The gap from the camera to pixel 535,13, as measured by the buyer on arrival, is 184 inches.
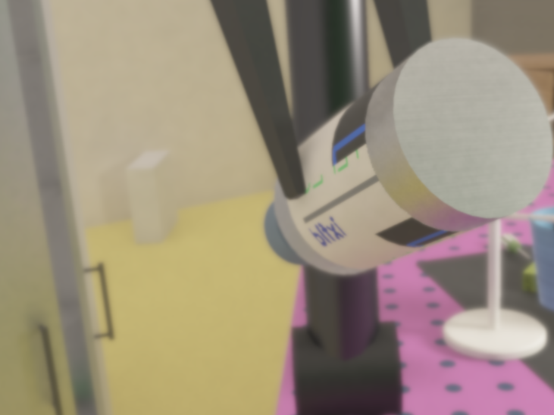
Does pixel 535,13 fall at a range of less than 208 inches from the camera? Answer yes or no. yes
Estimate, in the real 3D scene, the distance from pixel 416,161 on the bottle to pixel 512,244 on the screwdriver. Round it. 42 inches
